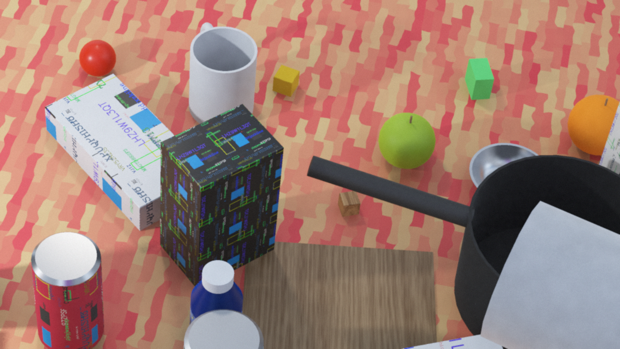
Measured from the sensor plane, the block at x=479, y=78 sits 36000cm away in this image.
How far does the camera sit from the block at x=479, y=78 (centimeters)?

I think there's been a mix-up: it looks like 176.1cm, not 36000cm.

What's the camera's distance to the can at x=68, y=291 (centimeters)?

141.7cm

